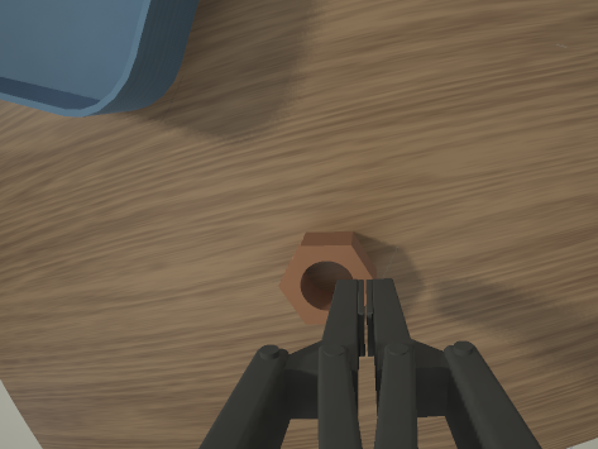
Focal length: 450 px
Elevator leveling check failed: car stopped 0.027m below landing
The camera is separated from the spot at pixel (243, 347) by 0.2m.
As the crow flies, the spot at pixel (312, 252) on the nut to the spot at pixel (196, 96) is 0.08m.
